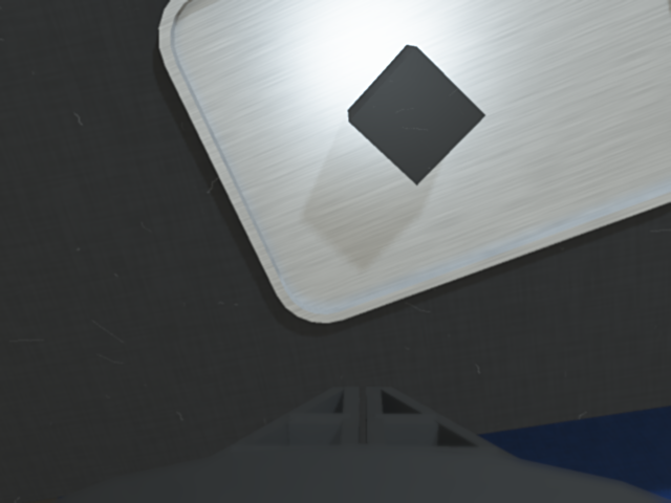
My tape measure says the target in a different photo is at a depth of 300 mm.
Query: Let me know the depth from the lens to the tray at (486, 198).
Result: 374 mm
